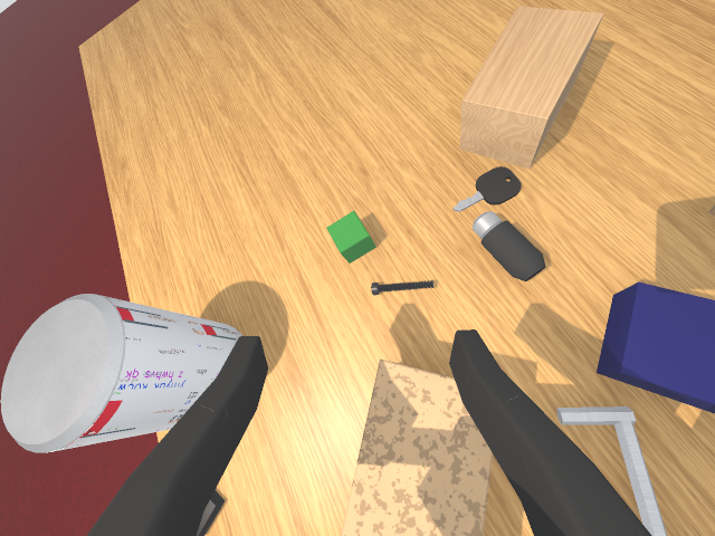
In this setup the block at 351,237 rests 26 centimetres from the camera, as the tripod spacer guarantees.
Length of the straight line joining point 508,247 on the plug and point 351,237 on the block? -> 12 centimetres
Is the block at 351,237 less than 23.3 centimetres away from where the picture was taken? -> No
